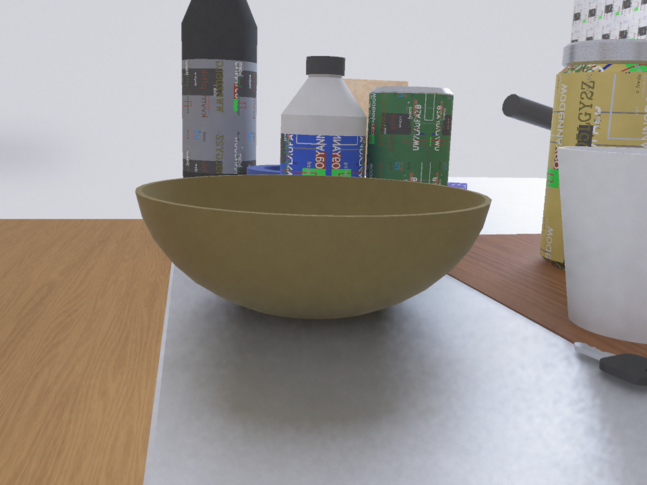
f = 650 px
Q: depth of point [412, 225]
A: Roughly 273 mm.
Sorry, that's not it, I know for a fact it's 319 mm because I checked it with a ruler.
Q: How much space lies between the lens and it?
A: 319 mm.
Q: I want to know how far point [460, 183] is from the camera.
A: Roughly 883 mm.
